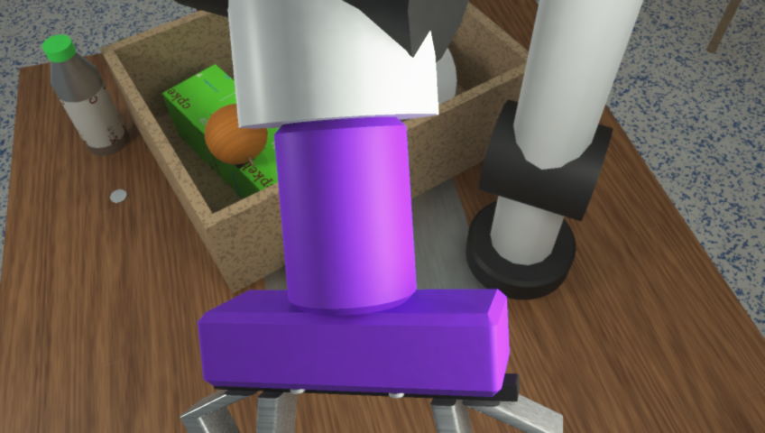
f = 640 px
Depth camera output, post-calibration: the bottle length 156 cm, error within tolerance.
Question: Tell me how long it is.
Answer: About 156 mm, going by the photo. Is 156 cm a typo?

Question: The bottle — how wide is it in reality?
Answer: It measures about 49 mm.

